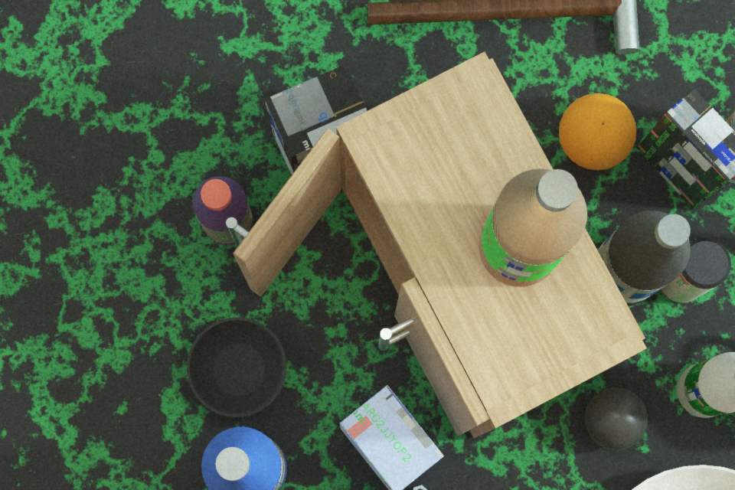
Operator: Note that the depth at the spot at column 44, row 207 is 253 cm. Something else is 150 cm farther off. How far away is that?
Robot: 403 cm
